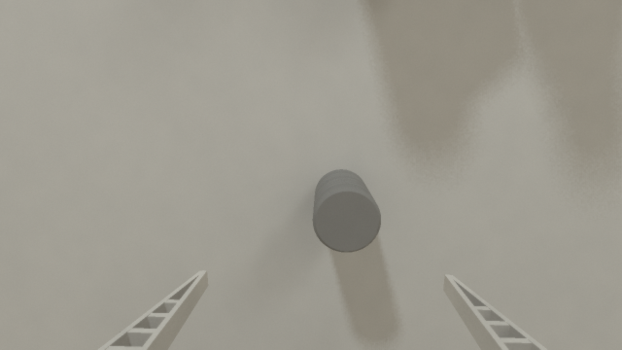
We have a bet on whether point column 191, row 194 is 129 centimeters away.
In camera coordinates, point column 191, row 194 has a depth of 16 centimeters.
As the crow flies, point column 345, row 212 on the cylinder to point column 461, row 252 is 9 centimeters.
